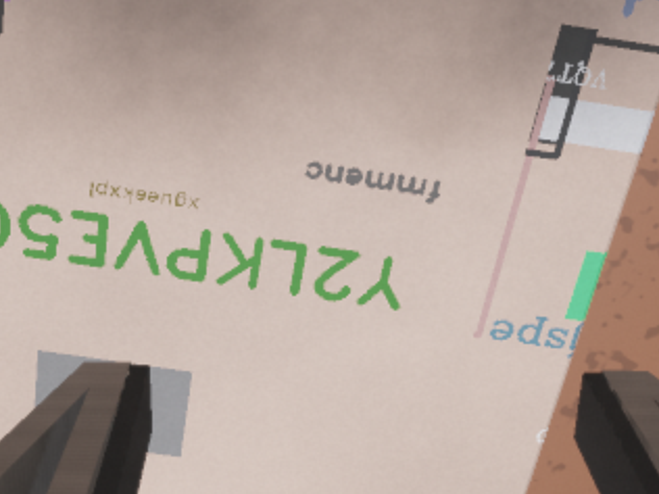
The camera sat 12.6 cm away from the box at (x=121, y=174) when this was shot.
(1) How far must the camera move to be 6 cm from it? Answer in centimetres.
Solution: 6.6 cm.
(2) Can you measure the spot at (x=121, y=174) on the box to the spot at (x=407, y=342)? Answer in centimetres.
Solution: 4.6 cm.
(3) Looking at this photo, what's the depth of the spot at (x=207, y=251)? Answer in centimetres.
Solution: 13.2 cm.
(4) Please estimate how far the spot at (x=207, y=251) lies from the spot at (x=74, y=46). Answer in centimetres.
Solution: 3.2 cm.
